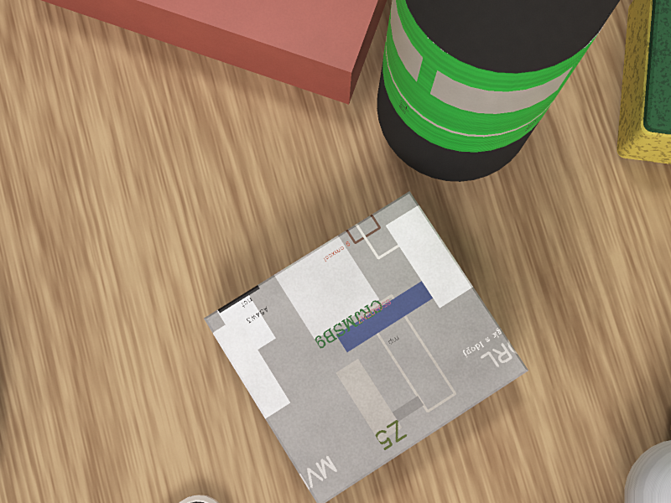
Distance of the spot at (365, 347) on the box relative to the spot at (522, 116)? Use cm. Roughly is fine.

9 cm or so.

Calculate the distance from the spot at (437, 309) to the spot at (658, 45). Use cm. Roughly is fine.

It comes to 12 cm.

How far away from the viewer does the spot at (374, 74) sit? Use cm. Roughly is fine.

About 40 cm from the camera.

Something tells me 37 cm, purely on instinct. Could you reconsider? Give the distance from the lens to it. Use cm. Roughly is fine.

40 cm from the camera.

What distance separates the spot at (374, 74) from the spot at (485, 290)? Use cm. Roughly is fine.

My estimate is 9 cm.

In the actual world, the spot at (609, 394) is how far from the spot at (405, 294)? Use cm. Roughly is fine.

Close to 9 cm.

